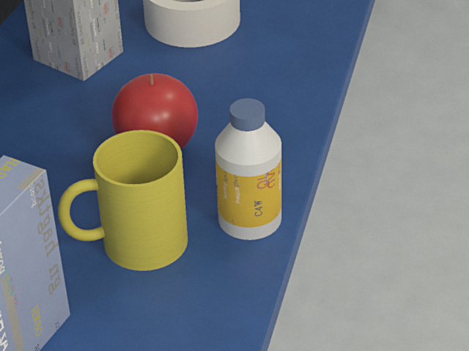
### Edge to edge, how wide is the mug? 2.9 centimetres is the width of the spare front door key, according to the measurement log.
10.8 centimetres

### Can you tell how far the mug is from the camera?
102.6 centimetres

